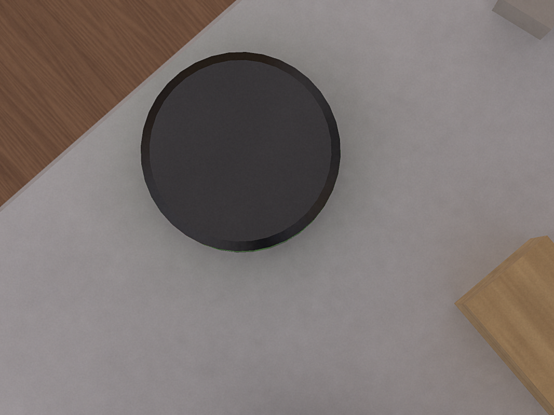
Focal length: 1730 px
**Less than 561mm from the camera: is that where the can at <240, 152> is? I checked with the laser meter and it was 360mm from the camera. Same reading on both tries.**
Yep

